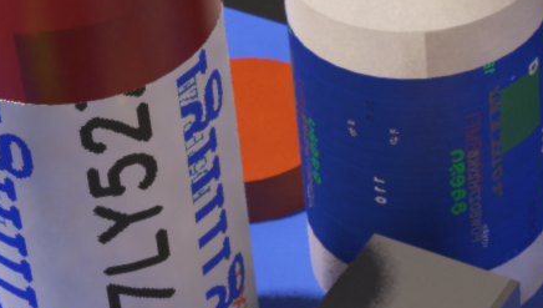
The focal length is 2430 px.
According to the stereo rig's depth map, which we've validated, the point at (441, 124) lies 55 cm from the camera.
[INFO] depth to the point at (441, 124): 55 cm
